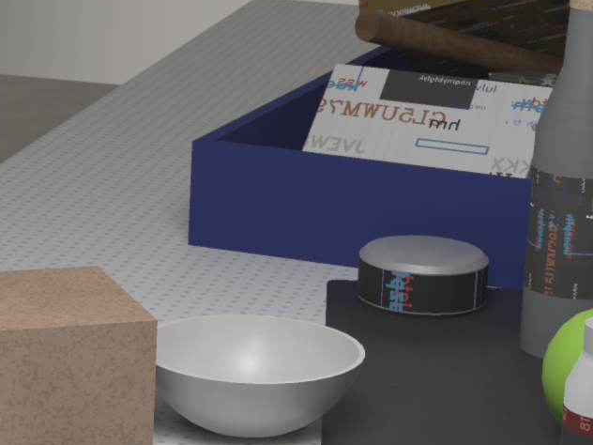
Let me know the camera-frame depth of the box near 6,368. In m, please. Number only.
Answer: 1.176
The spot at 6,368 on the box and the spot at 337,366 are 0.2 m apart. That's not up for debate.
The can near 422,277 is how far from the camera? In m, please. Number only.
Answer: 1.446
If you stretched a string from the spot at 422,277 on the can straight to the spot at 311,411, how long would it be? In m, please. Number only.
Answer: 0.253
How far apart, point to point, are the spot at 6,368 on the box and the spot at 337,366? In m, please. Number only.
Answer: 0.2
